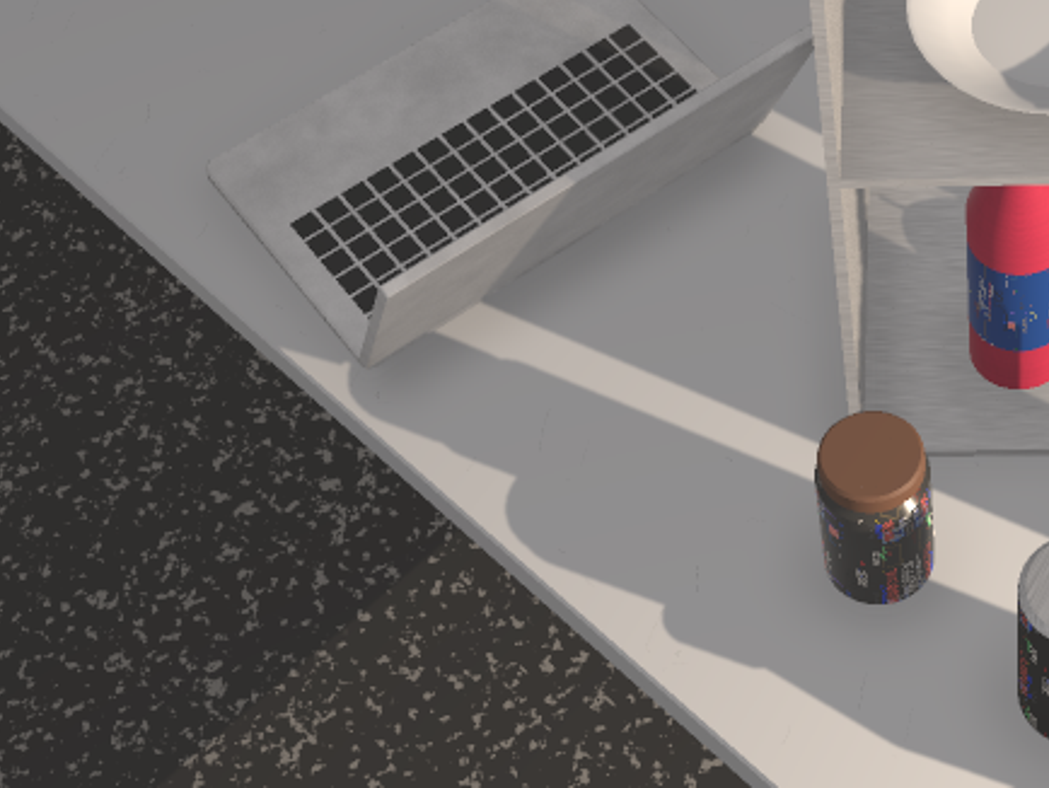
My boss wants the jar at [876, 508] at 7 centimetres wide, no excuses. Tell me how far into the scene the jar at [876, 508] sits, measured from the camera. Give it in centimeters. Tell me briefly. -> Close to 133 centimetres.
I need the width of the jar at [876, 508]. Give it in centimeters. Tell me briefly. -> Maybe 6 centimetres.
